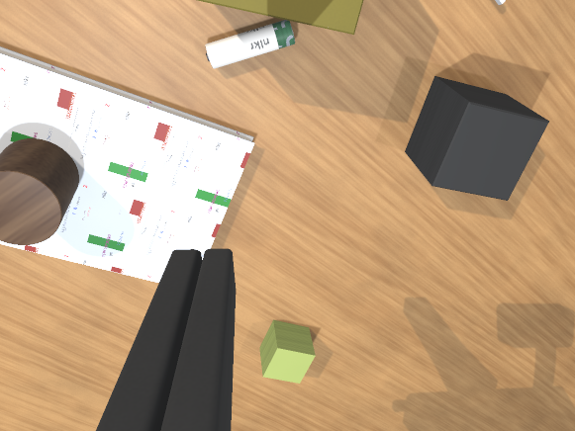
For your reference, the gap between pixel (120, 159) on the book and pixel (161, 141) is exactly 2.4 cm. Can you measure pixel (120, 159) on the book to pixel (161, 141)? 2.4 cm
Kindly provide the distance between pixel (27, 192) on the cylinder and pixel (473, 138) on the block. ~21 cm
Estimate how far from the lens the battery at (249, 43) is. ~24.7 cm
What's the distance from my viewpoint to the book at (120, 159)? ~27.1 cm
